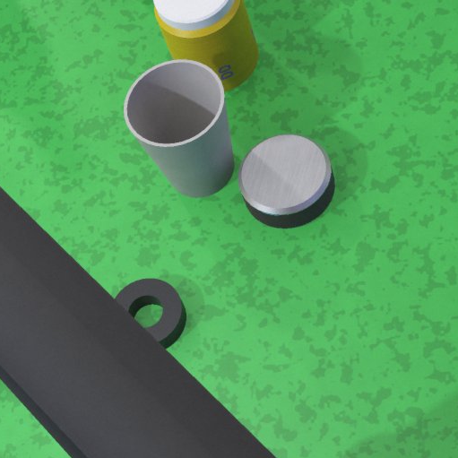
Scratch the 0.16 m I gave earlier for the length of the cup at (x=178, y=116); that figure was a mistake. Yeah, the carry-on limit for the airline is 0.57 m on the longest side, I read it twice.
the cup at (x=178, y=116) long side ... 0.13 m
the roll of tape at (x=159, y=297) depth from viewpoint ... 1.25 m
